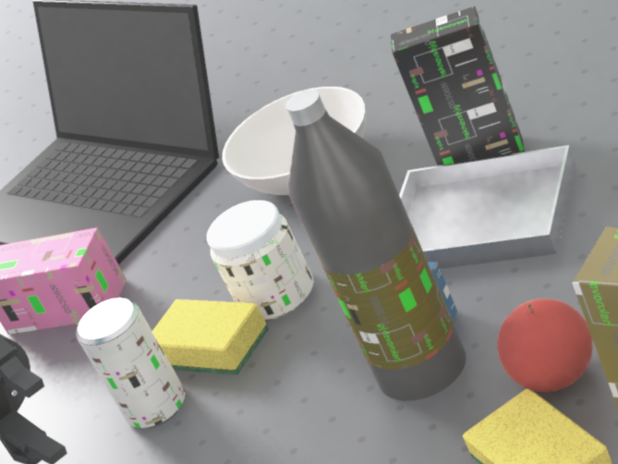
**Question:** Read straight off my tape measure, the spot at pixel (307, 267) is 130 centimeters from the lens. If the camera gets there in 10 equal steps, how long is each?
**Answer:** 13 centimeters

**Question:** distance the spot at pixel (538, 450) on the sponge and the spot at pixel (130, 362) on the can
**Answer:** roughly 33 centimeters

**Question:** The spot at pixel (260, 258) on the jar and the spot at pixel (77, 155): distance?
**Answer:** roughly 44 centimeters

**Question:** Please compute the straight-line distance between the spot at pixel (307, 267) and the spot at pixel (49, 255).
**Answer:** roughly 24 centimeters

